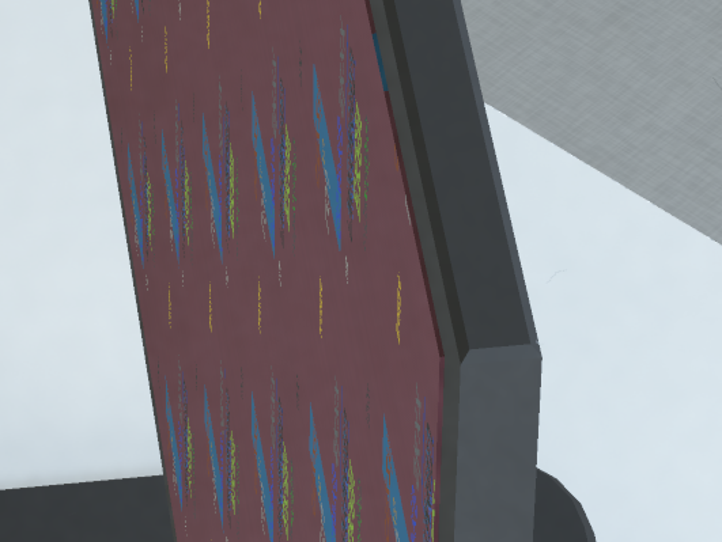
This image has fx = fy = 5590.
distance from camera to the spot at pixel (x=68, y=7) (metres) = 1.19
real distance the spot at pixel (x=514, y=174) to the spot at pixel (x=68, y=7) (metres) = 0.107
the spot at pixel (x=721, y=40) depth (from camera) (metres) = 2.5
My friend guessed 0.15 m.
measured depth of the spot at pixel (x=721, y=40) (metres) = 2.5
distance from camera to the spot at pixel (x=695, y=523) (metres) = 1.086
